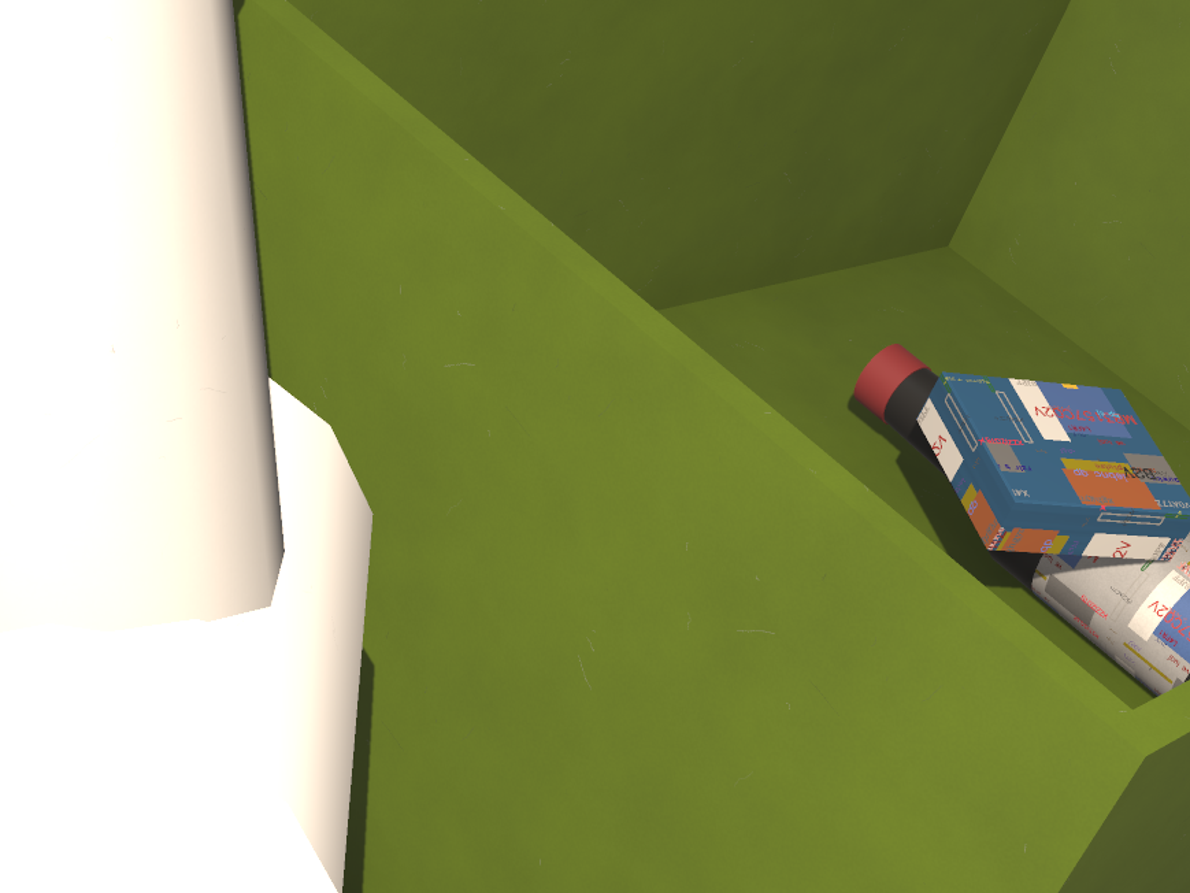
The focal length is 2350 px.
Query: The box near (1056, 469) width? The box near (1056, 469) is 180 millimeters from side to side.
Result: Using the given value, 180 millimeters.
